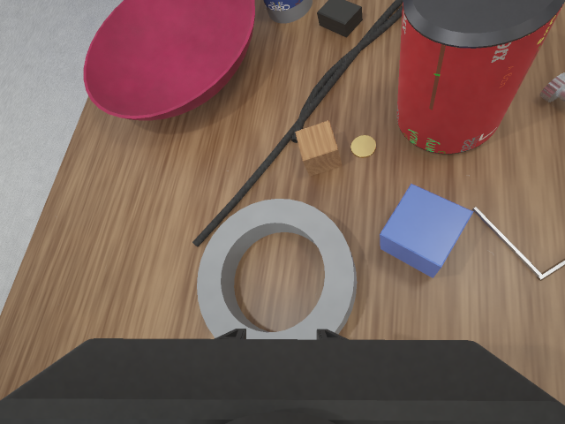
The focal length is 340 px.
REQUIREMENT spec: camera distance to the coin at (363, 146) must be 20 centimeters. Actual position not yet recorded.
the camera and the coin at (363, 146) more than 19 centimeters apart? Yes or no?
yes
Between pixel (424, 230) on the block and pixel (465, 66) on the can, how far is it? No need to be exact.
9 centimeters
